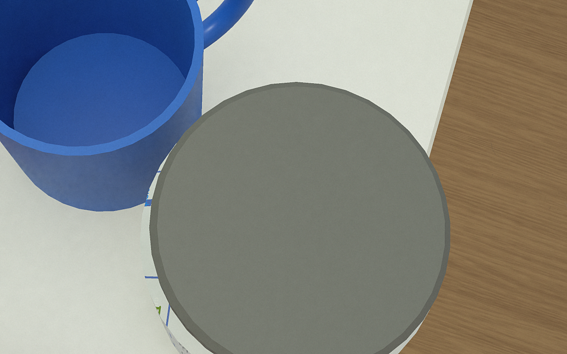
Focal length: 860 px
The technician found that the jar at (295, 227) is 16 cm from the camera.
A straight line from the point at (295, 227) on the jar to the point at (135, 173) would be 8.2 cm long.
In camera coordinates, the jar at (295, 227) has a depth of 16 cm.
